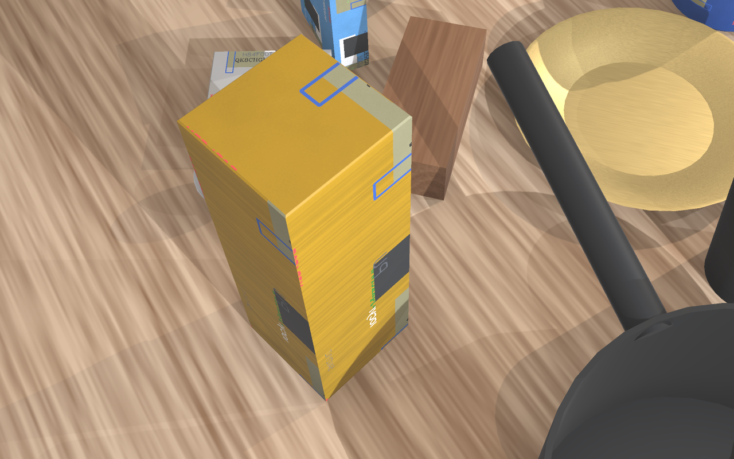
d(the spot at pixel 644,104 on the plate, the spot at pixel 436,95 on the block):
16 cm.
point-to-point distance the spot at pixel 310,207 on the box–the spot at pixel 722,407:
30 cm.
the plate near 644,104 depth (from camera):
60 cm.
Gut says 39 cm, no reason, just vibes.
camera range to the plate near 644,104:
60 cm.
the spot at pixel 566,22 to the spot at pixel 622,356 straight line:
31 cm.
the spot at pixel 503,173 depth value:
58 cm.
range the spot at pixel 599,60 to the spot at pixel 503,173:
13 cm.
